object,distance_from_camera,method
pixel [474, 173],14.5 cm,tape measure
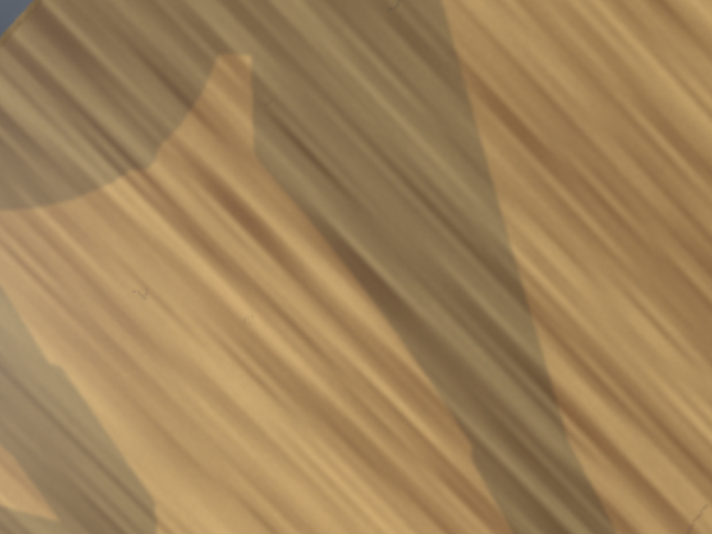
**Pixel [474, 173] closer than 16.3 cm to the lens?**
Yes.

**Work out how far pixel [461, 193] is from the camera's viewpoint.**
14.5 cm.

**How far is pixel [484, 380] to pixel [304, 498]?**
3.1 cm.

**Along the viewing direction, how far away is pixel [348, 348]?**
14.8 cm.

